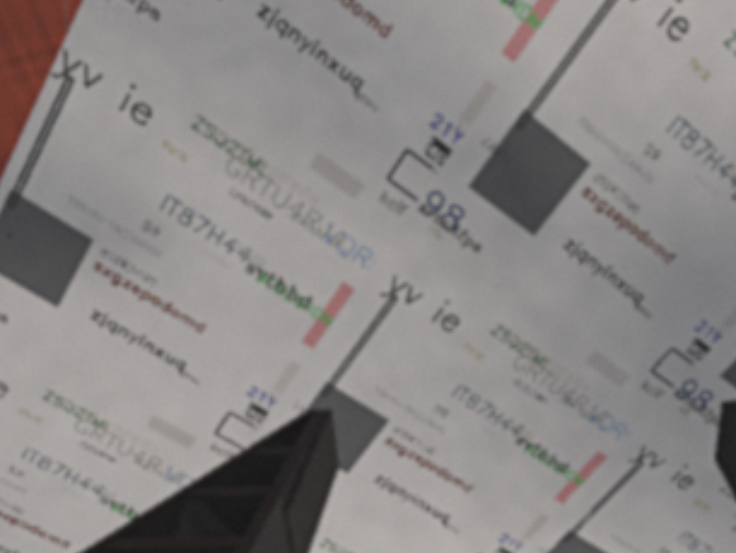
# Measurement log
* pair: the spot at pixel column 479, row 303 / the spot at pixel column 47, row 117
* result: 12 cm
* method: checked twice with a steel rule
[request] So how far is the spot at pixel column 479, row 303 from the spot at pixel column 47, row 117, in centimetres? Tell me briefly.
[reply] The stated value is 12 cm.
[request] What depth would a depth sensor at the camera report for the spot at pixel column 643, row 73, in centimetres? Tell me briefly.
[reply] The depth is 18.3 cm.
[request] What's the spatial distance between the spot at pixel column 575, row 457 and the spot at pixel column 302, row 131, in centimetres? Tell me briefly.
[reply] I get 12.6 cm.
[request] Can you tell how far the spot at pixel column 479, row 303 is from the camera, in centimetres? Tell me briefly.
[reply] Depth: 20.6 cm.
